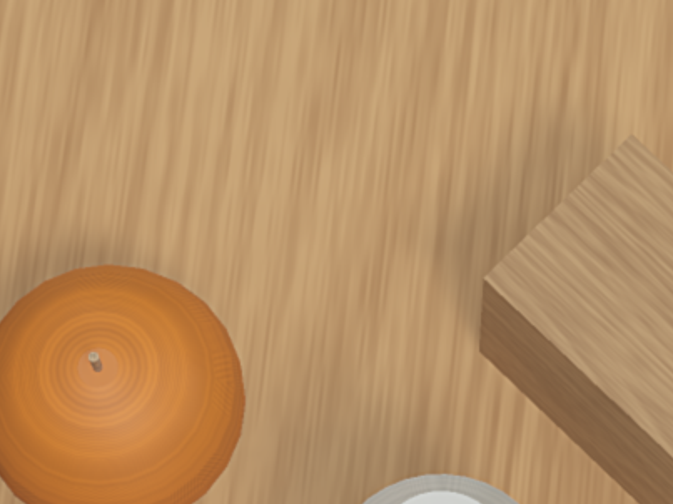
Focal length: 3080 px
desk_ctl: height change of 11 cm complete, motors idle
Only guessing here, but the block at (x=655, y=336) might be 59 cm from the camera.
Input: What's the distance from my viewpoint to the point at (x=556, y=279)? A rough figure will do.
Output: Approximately 75 cm
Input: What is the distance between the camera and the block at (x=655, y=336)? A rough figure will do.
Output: Approximately 75 cm
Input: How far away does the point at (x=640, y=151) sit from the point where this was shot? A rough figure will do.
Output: Approximately 76 cm
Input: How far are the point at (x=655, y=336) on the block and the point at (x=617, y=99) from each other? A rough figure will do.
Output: Approximately 11 cm
